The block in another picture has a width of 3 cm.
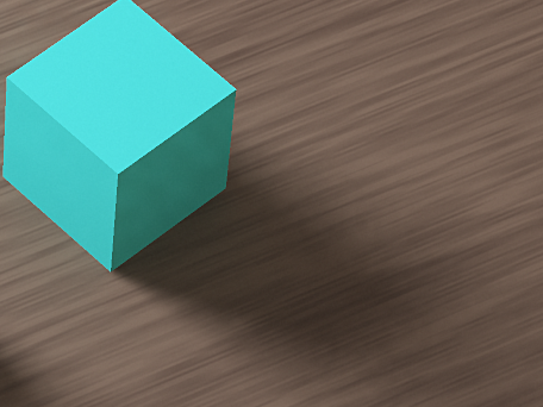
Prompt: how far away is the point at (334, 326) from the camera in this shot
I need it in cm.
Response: about 85.6 cm

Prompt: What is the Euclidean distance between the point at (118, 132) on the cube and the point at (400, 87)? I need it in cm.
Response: about 7.7 cm

